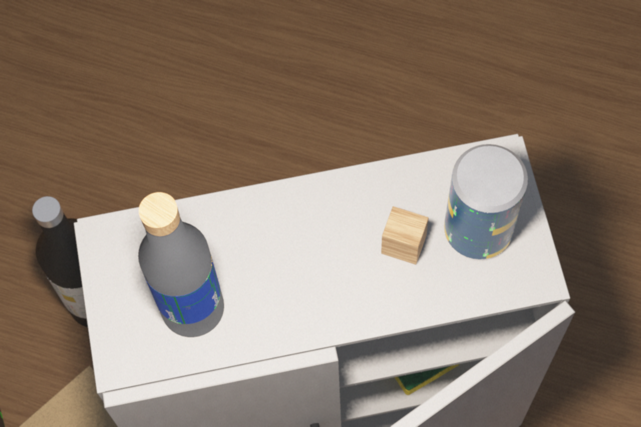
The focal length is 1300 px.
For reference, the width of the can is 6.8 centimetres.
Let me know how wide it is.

6.8 centimetres

